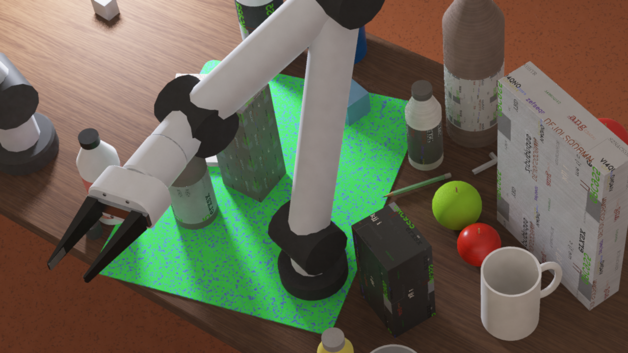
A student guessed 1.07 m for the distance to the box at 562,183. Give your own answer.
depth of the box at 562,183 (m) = 1.69
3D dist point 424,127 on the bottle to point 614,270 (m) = 0.35
